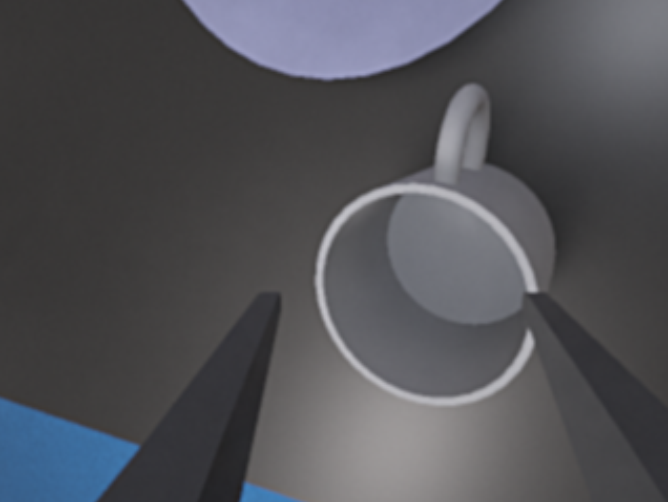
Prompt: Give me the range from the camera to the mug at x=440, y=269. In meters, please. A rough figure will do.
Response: 0.25 m

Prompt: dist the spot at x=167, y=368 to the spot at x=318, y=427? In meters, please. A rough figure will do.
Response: 0.14 m

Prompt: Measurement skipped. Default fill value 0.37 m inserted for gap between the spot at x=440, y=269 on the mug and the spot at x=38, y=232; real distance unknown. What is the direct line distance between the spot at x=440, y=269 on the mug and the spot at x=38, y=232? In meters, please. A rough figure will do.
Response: 0.35 m

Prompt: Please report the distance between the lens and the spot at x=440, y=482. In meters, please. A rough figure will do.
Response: 0.3 m

